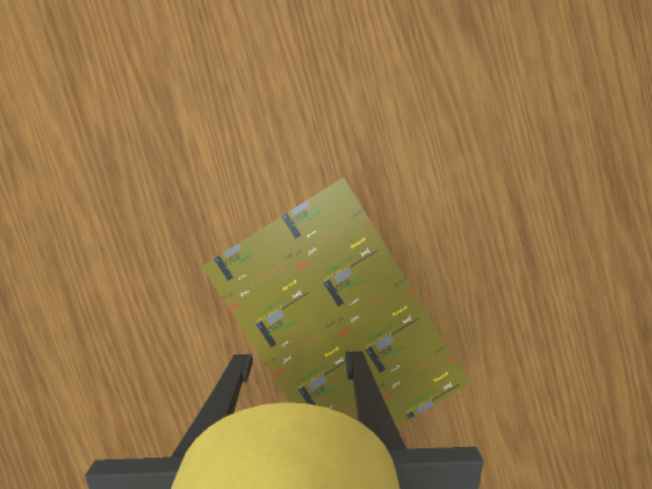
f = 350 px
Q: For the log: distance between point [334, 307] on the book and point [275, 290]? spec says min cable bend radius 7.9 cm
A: about 4.4 cm
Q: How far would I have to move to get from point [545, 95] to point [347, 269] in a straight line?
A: about 20.3 cm
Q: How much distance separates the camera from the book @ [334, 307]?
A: about 24.9 cm
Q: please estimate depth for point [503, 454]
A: about 28.7 cm
